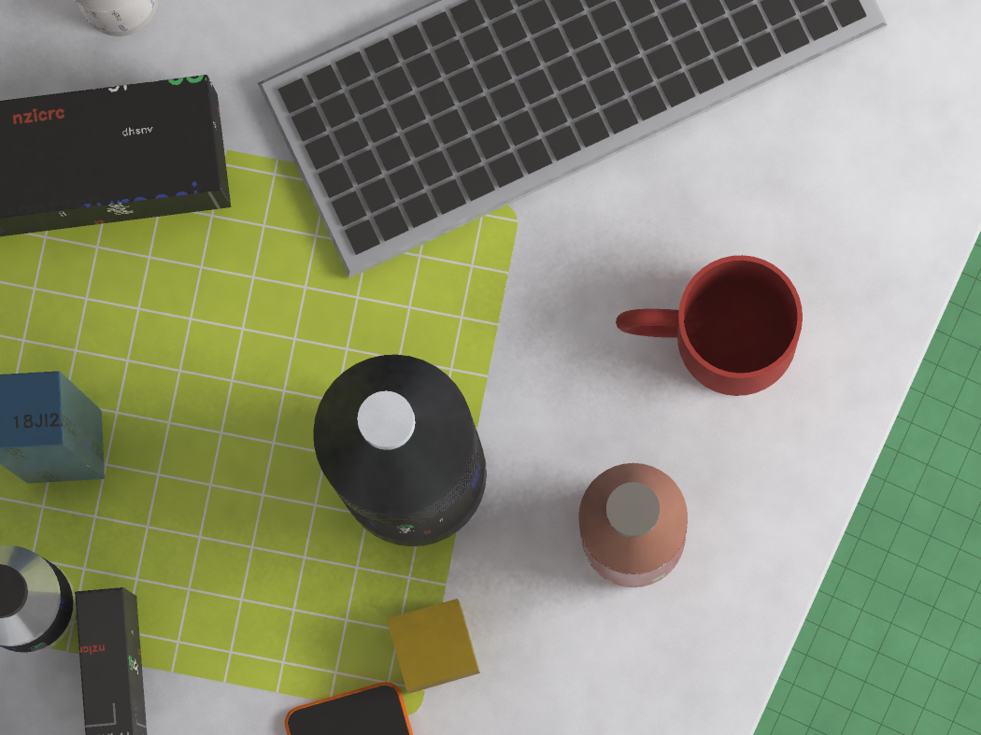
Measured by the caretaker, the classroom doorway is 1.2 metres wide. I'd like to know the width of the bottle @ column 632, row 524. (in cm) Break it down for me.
Distance: about 269.7 cm
Opposite edges: (579, 525), (687, 525)
Span in the image = 687 - 579 = 108 px
Focal length: about 4750 px
Physical span = distance * span in the image / focal length = 269.7 * 108 / 4750 = 6.1 cm
